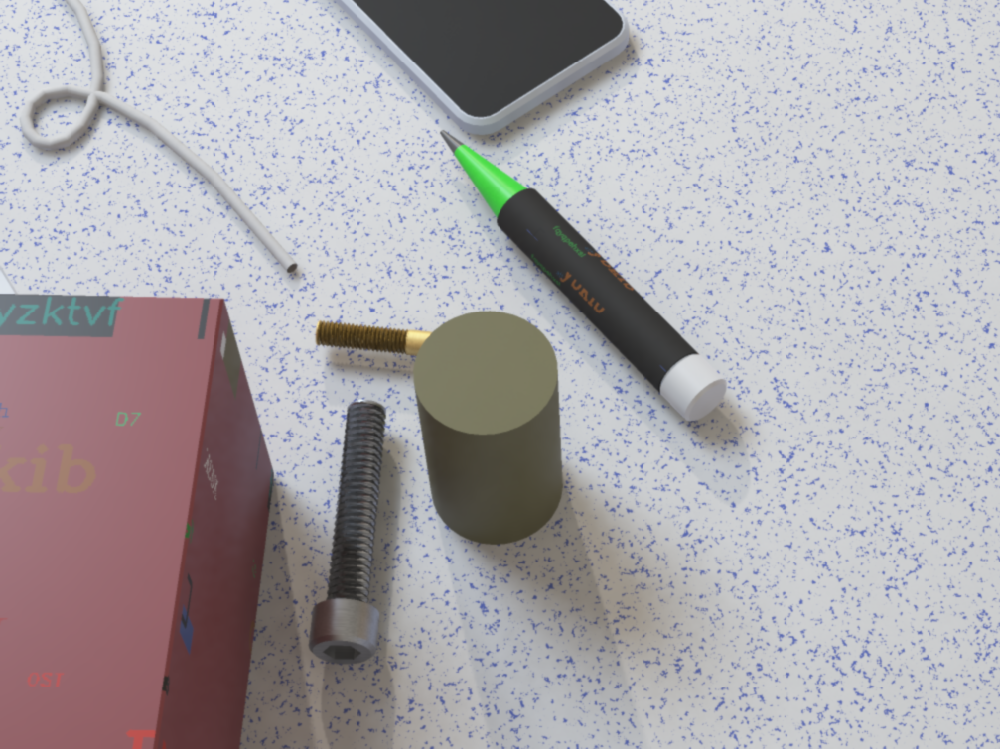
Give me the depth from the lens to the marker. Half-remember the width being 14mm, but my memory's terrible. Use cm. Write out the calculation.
Physical size: about 1.6 cm
Opposite edges: (558, 288), (595, 251)
Apparent size = sqrt((595 - 558)^2 + (288 - 251)^2) = 52 px
Focal length: about 2110 px
Distance = focal length * physical size / apparent size = 2110 * 1.6 / 52 = 64.9 cm
